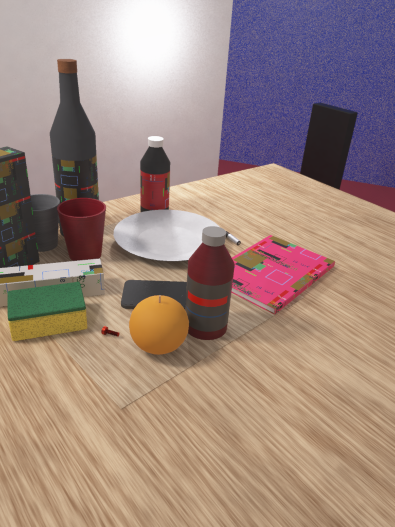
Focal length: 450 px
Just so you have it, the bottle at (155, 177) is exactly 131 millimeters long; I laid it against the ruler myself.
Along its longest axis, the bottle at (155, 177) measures 131 millimeters.
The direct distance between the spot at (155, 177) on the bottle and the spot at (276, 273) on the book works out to 287 millimeters.
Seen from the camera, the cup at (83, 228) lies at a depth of 660 millimeters.
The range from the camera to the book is 691 millimeters.
